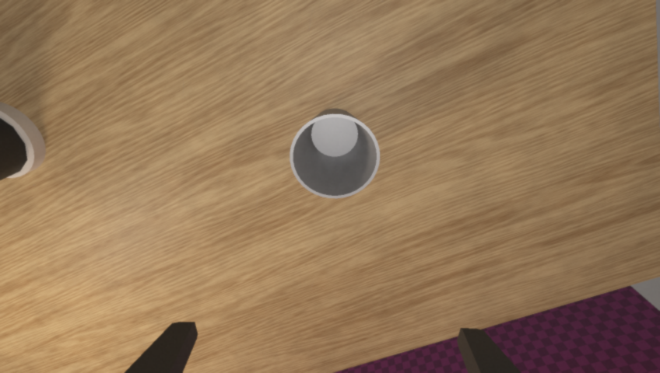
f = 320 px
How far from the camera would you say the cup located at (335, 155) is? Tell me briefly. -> The cup located at (335, 155) is at a depth of 390 mm.
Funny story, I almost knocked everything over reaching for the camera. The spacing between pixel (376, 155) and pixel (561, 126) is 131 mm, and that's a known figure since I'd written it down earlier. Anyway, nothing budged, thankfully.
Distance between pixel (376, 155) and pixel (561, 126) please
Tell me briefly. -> The Euclidean distance from pixel (376, 155) to pixel (561, 126) measures 131 mm.
